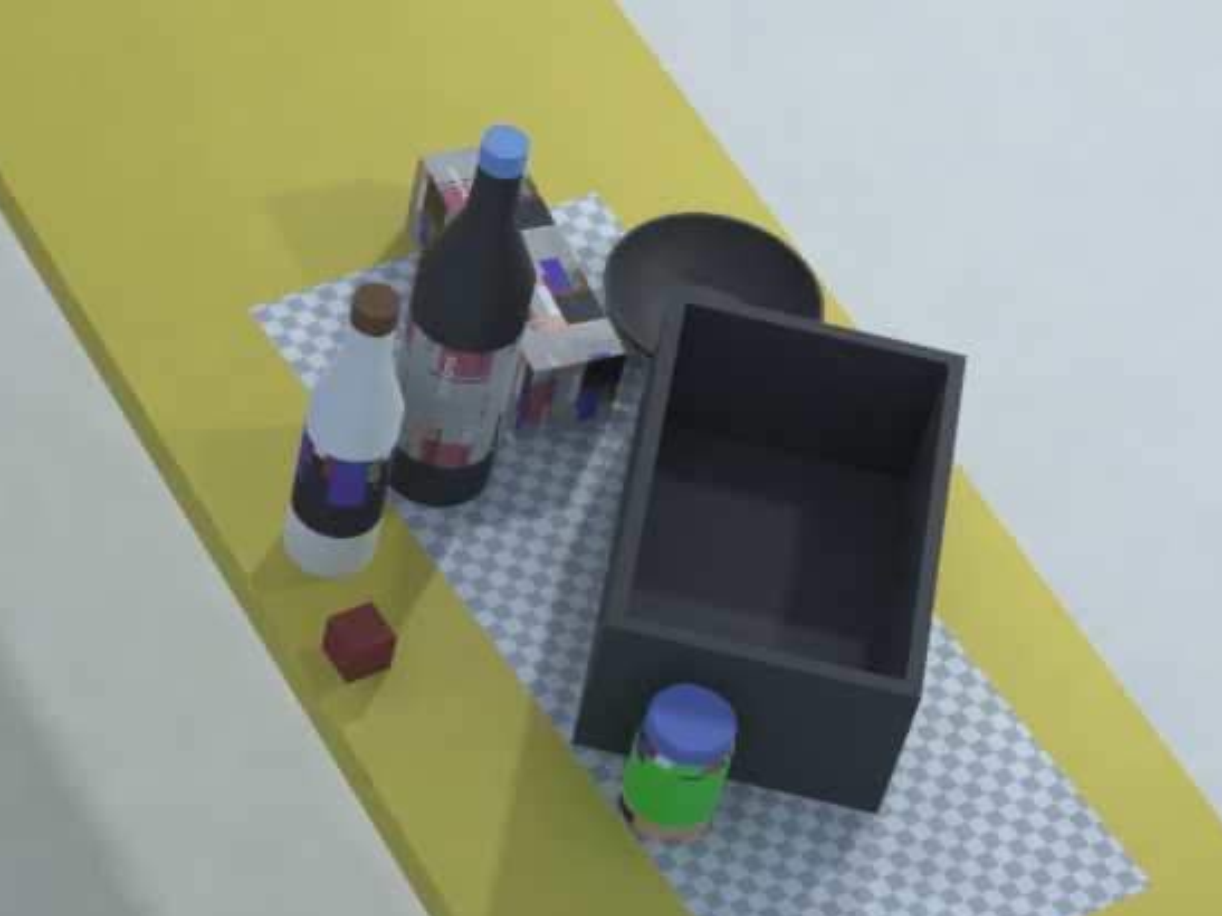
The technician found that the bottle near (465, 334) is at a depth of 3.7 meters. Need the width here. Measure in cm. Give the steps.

Depth ≈ 370.0 cm (your figure)
Edge pixels: (409, 302), (524, 328)
Apparent size = √((524 - 409)² + (328 - 302)²) = 118 px
Focal length ≈ 4320 px
Physical size = depth · apparent size / focal length = 370.0 · 118 / 4320 = 10.1 cm
